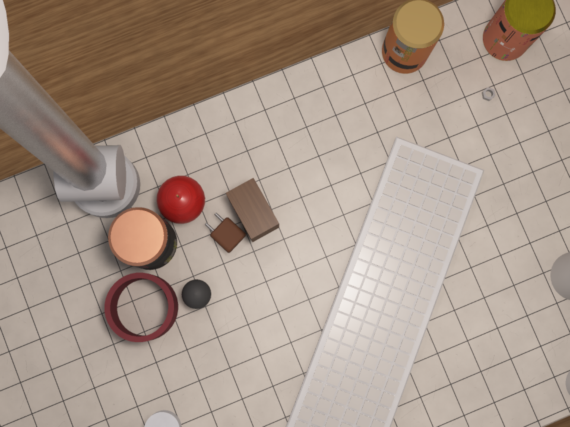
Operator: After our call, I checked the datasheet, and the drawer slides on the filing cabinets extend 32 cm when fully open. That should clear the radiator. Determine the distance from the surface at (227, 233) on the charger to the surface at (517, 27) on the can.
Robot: About 46.5 cm.
